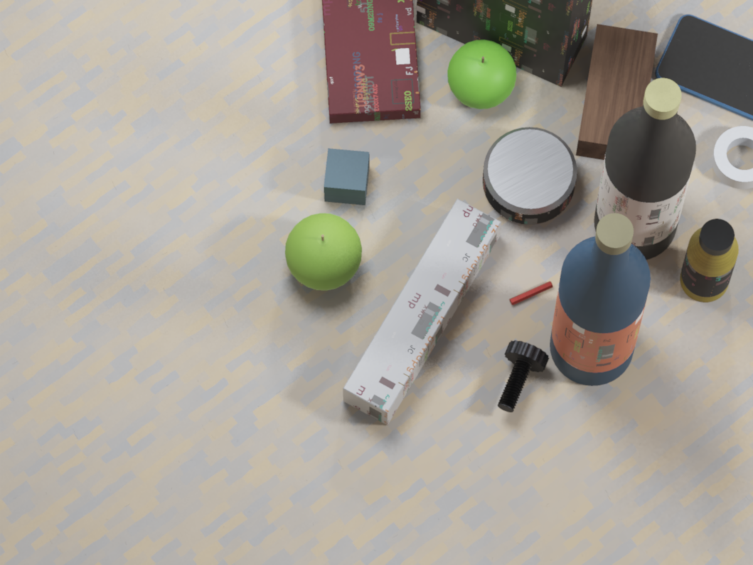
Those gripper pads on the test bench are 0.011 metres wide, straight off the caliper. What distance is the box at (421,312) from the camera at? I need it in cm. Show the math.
Real size ≈ 21.1 cm
Endpoints: (362, 411), (481, 211)
Apparent size = √((481 − 362)² + (411 − 211)²) = 233 px
Focal length ≈ 3170 px
Depth = focal length × real size / apparent size = 3170 × 21.1 / 233 = 287.1 cm
